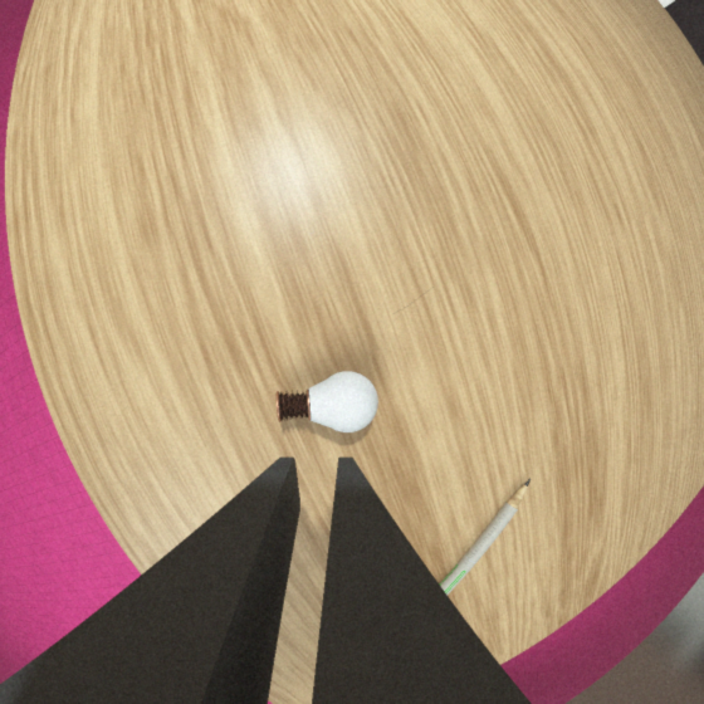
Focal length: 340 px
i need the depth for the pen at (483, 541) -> Its depth is about 173 millimetres.
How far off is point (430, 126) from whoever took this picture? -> Estimated at 155 millimetres.
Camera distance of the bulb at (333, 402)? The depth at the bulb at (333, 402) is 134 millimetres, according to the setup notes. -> Based on your figure, 134 millimetres.
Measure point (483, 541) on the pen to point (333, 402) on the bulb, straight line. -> 135 millimetres
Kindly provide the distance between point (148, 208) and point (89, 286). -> 50 millimetres
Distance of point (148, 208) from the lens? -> 136 millimetres from the camera.
